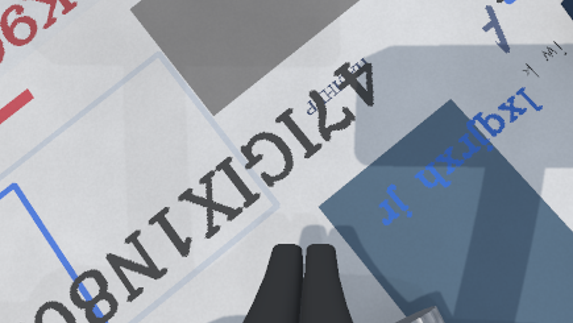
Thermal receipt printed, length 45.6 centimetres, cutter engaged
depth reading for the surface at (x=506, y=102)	14.3 centimetres
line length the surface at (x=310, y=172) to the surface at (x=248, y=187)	1.8 centimetres
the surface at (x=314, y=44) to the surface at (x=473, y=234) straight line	7 centimetres
